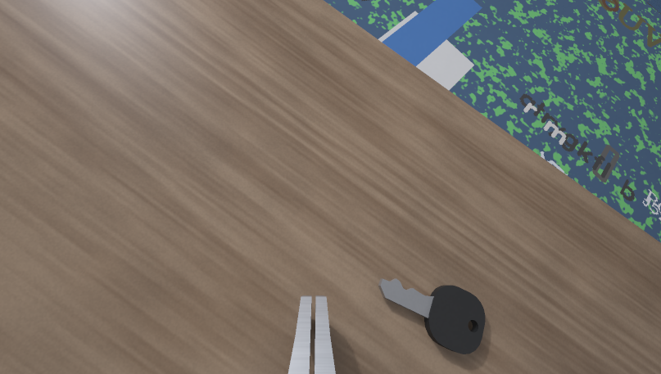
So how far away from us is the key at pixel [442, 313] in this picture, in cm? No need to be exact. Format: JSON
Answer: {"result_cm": 11}
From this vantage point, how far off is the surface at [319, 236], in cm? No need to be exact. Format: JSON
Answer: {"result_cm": 11}
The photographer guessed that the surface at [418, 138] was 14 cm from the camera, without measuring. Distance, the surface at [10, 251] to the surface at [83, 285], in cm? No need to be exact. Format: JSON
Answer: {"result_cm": 2}
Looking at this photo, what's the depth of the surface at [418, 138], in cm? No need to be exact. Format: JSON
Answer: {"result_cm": 13}
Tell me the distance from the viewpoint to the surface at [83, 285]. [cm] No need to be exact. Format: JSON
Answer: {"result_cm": 9}
